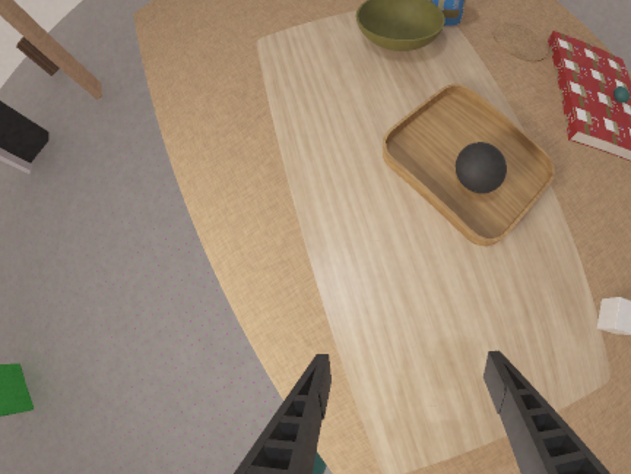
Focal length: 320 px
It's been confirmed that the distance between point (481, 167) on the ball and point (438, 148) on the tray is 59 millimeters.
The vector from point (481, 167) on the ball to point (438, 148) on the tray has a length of 59 millimeters.
